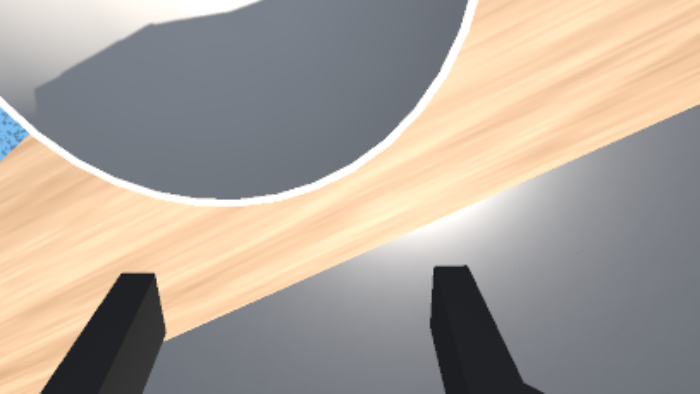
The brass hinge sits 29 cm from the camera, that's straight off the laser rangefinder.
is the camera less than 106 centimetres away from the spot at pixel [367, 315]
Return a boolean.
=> False
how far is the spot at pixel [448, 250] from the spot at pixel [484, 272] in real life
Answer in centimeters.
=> 11.1 centimetres
